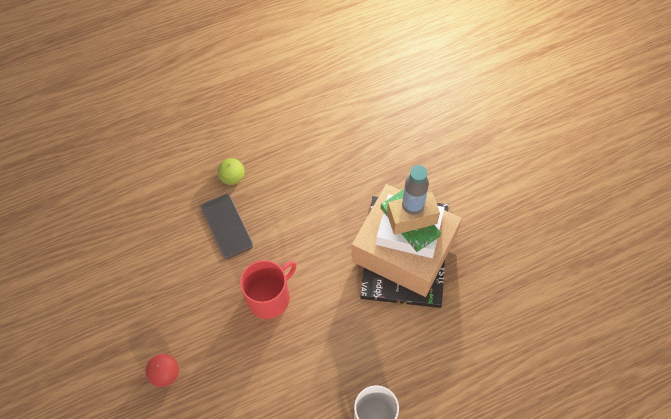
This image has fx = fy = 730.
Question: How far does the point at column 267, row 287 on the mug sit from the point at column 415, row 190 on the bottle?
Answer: 0.43 metres

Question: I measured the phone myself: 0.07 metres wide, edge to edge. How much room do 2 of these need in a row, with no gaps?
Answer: 0.14 metres

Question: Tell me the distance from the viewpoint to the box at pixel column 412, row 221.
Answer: 1.41 metres

